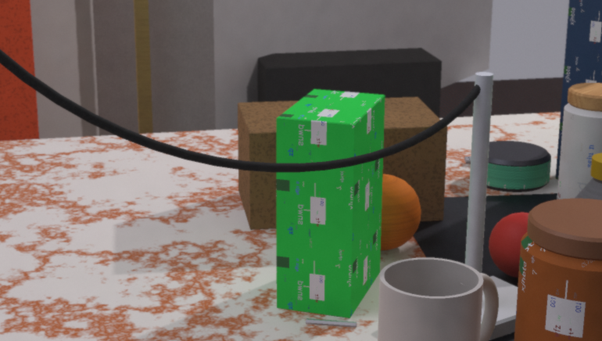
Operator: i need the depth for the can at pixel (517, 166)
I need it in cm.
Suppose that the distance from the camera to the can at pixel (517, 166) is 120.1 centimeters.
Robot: 120.1
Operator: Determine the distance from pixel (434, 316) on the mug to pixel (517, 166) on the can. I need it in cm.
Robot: 49.8
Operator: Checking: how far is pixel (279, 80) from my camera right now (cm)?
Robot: 418.8
